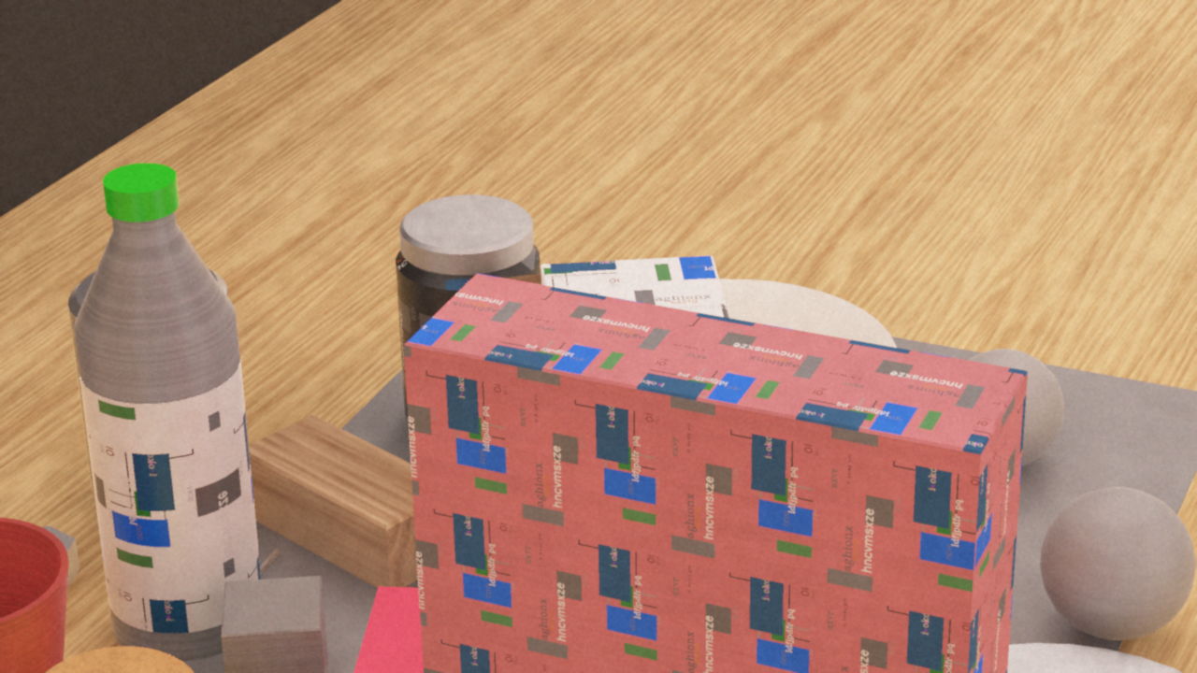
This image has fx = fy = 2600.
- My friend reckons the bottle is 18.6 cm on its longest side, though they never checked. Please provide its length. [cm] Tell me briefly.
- 22.3 cm or so.
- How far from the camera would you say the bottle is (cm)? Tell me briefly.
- The camera is 108.4 cm from the bottle.
